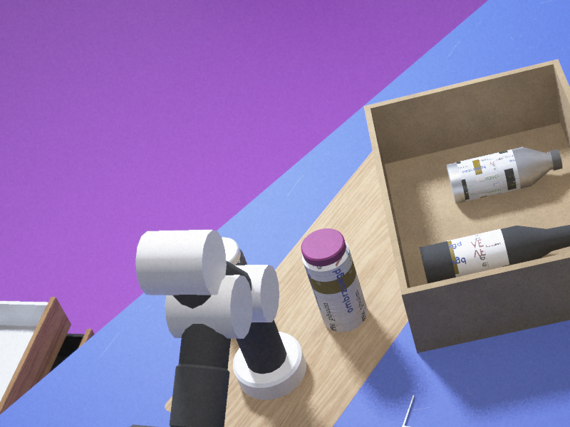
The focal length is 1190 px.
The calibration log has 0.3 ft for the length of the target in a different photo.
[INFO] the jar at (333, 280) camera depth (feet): 5.2
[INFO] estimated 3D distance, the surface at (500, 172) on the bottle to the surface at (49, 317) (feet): 3.9
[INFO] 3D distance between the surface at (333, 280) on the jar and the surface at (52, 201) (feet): 6.8
